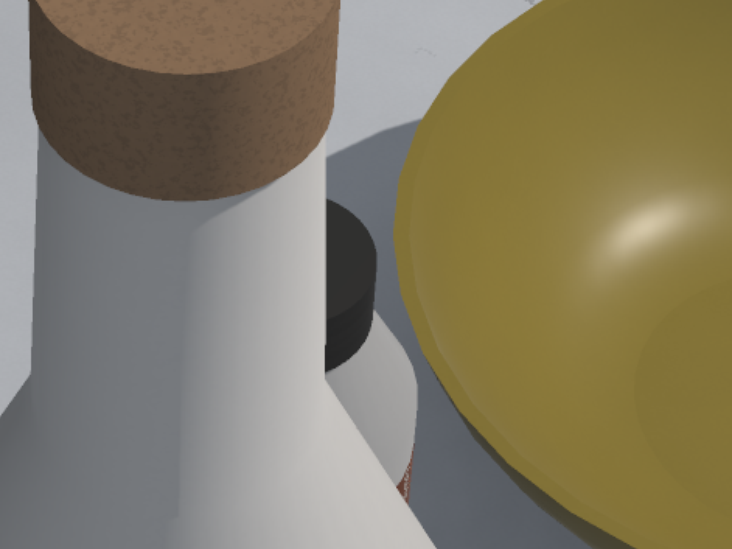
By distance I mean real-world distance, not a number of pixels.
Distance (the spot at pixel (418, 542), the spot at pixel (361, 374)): 17.5 centimeters
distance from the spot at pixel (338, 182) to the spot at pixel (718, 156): 7.8 centimeters
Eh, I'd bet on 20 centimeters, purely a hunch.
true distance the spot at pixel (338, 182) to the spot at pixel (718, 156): 7.8 centimeters
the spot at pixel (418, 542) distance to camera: 41.7 centimeters
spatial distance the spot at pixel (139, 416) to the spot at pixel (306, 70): 4.7 centimeters
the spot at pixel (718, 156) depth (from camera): 73.5 centimeters
